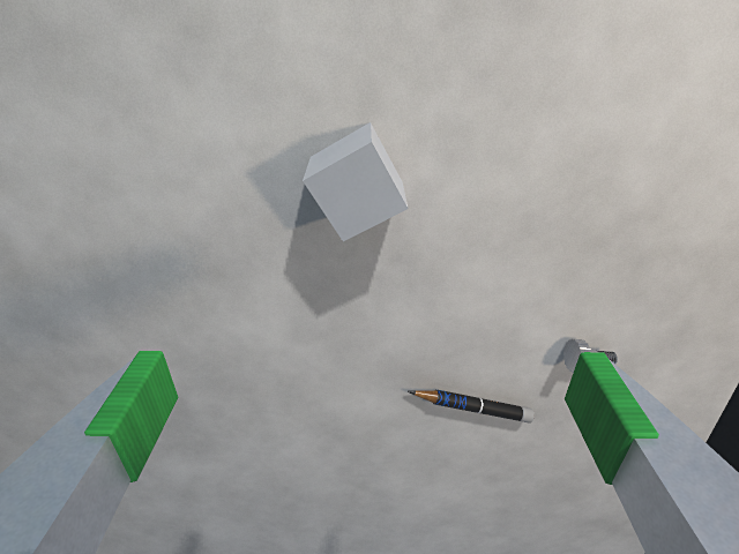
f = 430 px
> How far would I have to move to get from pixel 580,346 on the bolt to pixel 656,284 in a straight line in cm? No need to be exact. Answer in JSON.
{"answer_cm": 6}
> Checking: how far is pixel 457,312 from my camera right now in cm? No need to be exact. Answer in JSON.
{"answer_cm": 30}
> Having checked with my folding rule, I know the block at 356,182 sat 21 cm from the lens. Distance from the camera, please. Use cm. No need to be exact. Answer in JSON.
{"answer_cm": 21}
